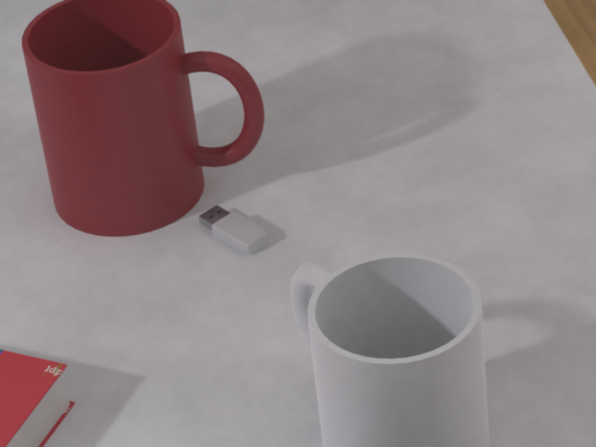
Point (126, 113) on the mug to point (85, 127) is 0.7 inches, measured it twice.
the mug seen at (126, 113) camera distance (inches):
32.4
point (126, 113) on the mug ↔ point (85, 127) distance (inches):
0.7
